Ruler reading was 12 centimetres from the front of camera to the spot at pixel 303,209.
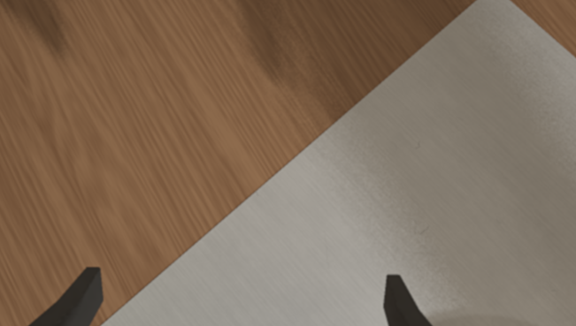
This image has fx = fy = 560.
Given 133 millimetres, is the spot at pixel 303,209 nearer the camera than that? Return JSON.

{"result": true}

